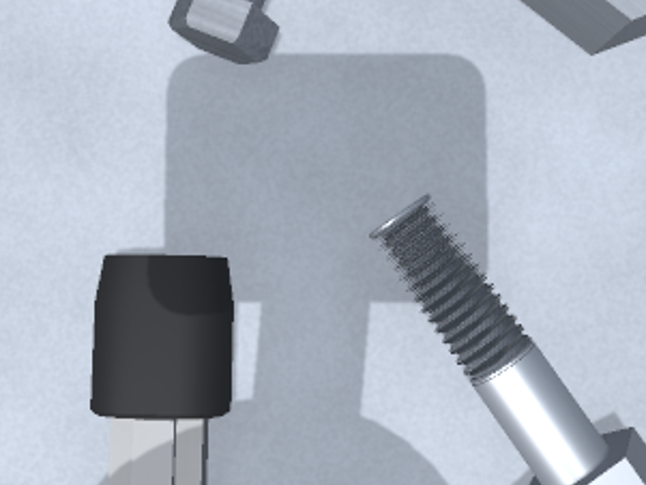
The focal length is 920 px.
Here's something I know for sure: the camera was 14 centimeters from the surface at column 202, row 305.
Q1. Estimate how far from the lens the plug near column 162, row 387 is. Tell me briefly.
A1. 14 centimeters.

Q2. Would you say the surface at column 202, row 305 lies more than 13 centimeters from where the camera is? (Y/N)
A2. Y

